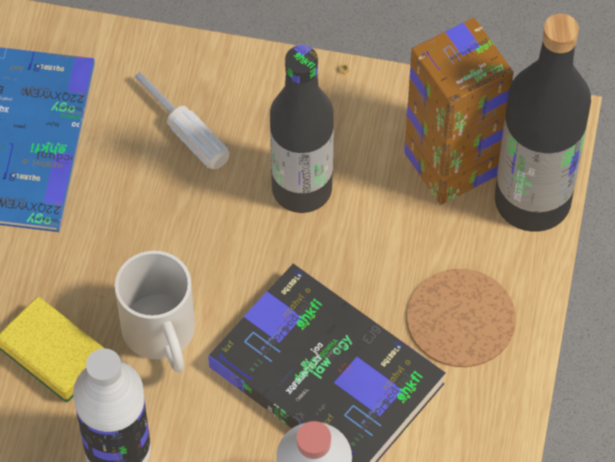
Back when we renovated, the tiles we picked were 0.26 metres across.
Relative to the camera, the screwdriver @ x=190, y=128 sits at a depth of 2.39 metres.
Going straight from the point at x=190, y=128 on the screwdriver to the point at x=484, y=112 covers 0.31 metres.
